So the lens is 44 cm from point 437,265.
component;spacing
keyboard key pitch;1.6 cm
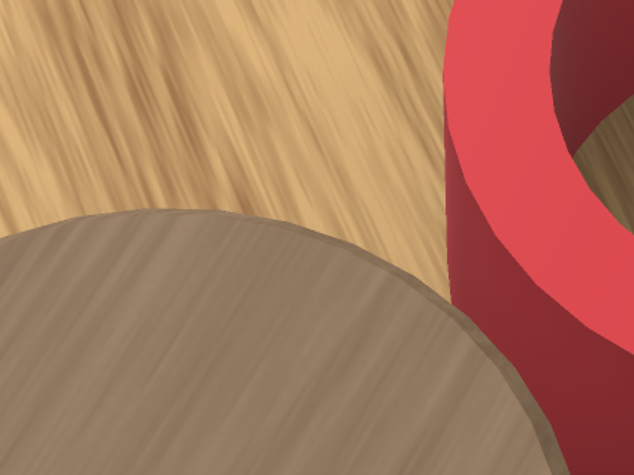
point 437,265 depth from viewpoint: 44 cm
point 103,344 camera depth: 28.1 cm
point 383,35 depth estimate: 46.2 cm
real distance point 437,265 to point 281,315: 16 cm
